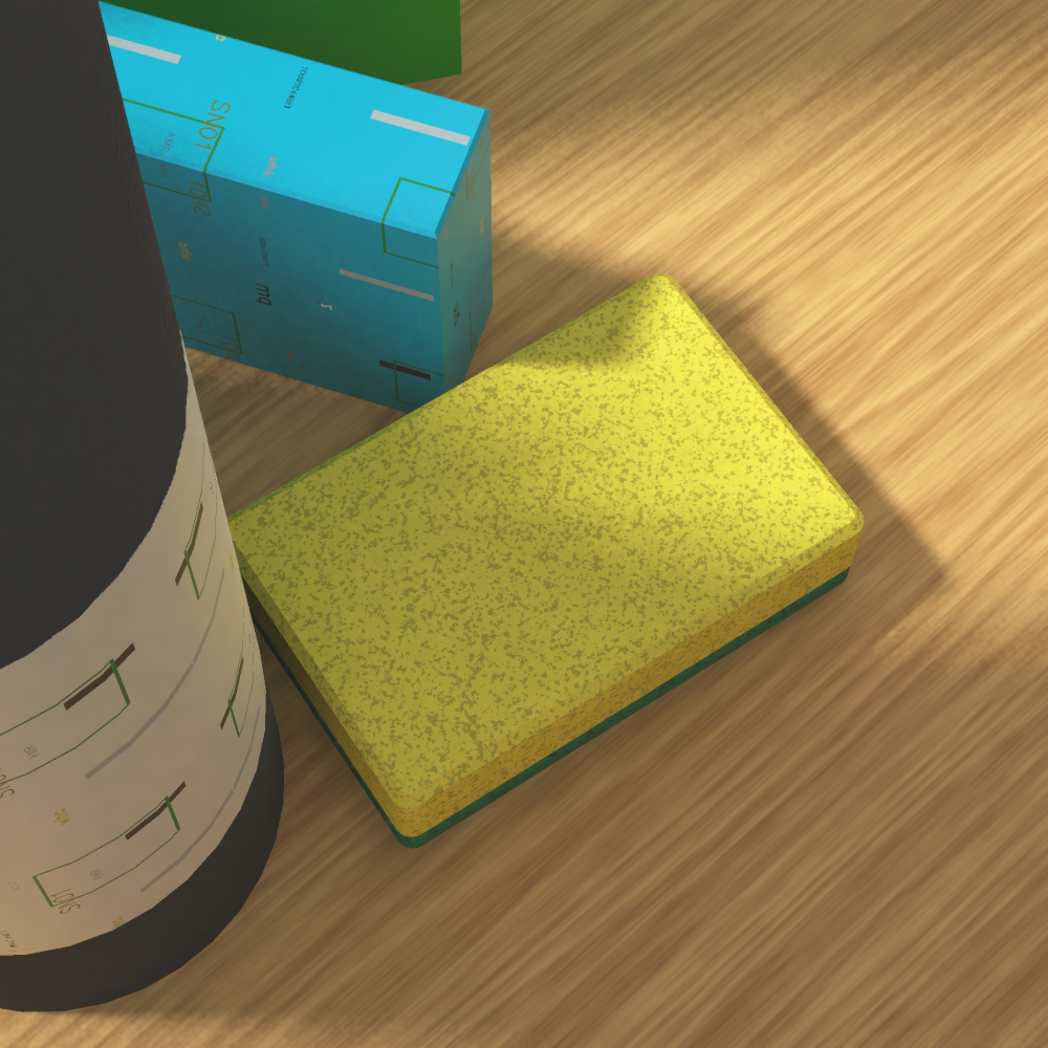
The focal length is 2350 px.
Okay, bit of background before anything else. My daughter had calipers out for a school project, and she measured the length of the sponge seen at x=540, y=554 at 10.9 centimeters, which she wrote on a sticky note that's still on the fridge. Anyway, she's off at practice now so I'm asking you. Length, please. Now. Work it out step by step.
True span = 10.9 cm (as stated)
Answer: 10.9 cm
